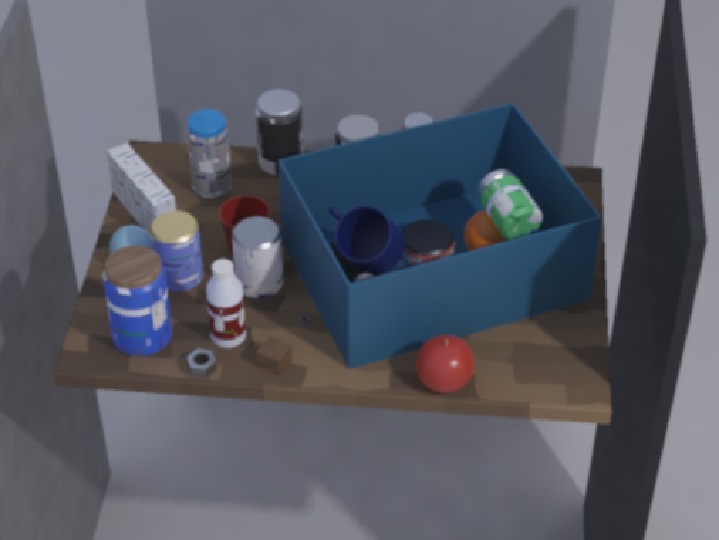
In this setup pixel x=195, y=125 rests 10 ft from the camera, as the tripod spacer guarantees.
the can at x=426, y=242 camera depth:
10 ft.
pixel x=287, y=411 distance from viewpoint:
14 ft.
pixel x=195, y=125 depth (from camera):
10 ft.
